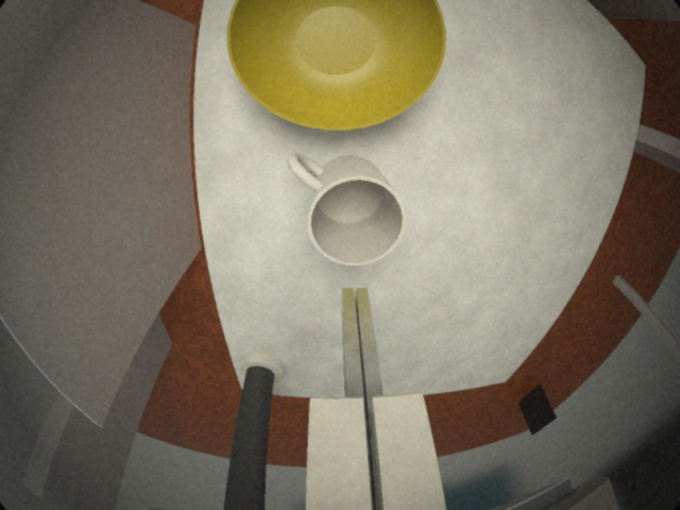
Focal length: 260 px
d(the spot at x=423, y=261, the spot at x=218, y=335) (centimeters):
132.8
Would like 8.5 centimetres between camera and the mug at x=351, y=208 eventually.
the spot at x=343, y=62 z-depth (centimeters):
20.9
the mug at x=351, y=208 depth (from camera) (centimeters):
29.7
